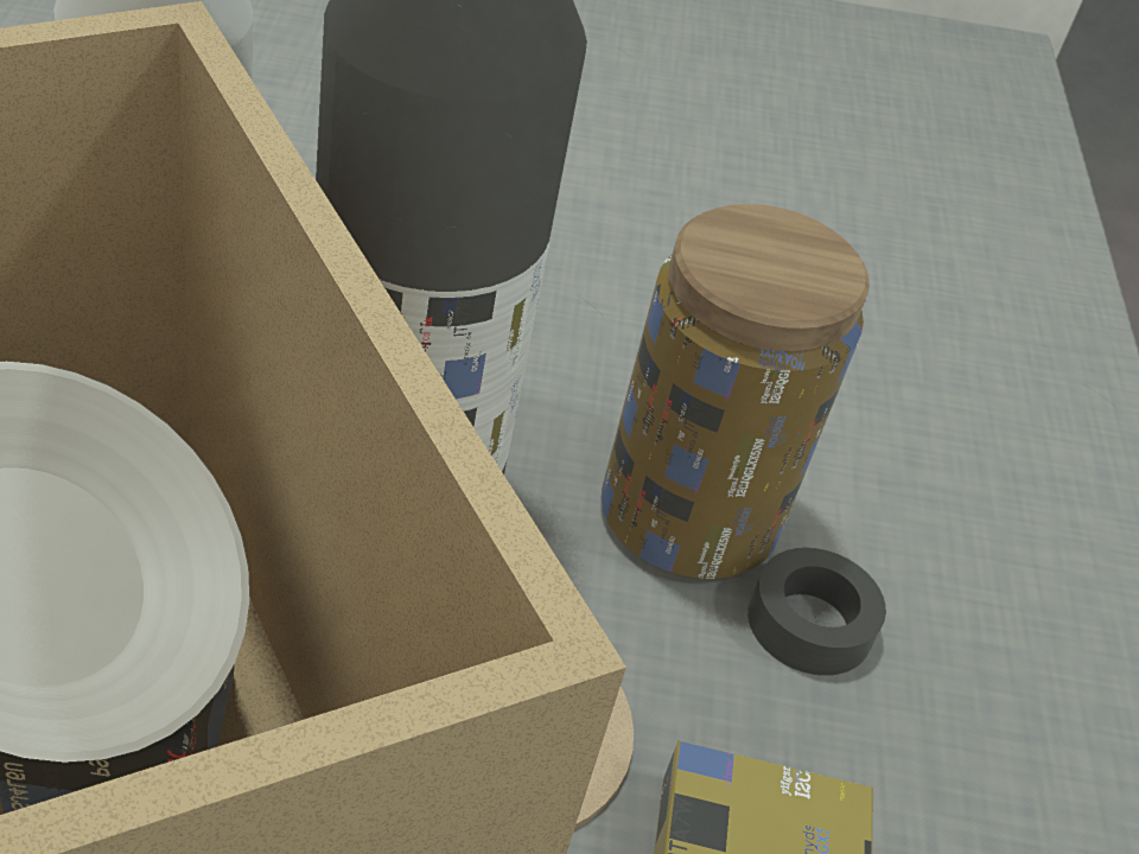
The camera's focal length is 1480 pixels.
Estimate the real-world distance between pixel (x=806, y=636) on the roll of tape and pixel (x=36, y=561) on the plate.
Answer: 12 inches
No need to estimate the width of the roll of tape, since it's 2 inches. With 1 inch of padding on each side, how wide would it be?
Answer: 4 inches
